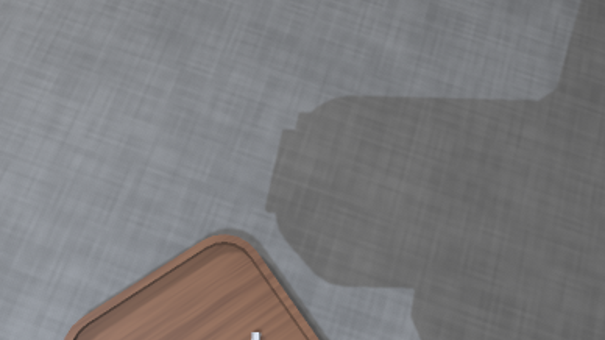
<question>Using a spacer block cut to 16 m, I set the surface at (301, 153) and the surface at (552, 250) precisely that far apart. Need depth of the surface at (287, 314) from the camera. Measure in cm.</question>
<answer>35 centimetres</answer>
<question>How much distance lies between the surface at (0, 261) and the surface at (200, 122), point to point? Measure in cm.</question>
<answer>14 centimetres</answer>
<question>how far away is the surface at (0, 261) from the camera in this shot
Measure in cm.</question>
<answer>34 centimetres</answer>
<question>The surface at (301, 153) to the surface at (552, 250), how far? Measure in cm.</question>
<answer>That 16 m doesn't fit this picture. I'd estimate 16 centimetres.</answer>
